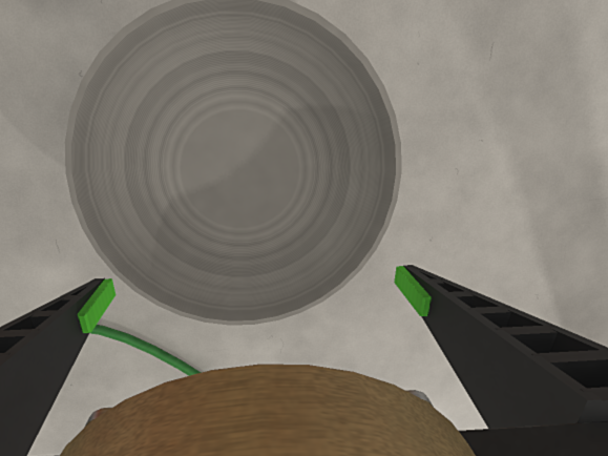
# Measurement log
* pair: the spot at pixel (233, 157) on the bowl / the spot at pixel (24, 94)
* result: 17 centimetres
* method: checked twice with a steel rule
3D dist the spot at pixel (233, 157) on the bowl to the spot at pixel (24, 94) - 17 centimetres
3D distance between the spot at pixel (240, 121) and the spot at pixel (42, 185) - 18.1 centimetres
